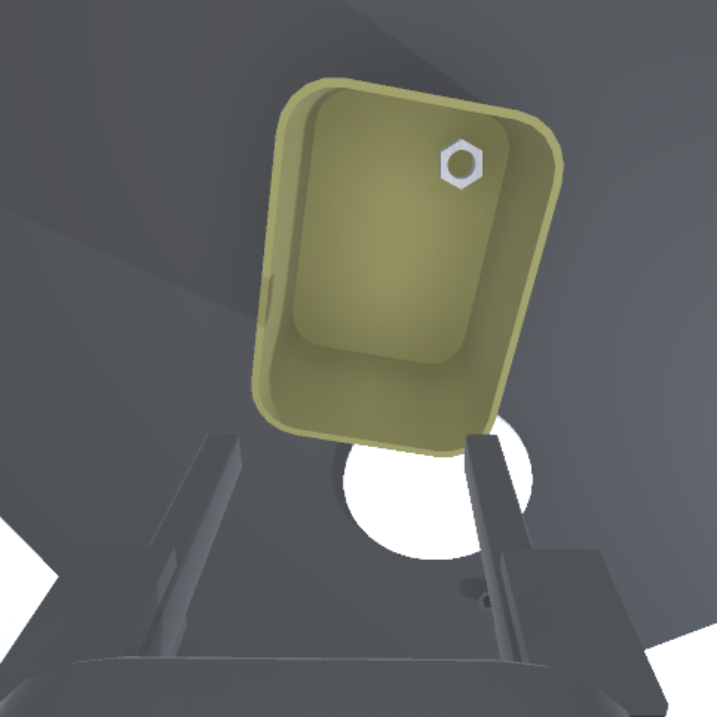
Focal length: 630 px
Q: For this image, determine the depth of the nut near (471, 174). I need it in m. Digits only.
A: 0.243
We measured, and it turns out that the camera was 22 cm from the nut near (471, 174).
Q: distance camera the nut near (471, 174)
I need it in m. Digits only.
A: 0.22
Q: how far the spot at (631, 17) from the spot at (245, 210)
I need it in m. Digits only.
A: 0.148
